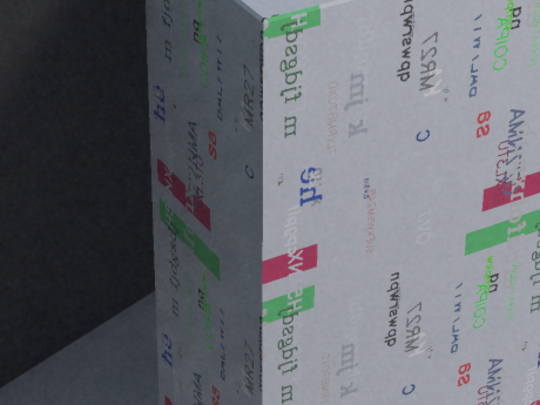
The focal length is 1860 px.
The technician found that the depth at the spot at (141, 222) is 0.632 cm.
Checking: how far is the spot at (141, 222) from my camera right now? 0.632 cm can't be right. It looks like about 0.632 m.
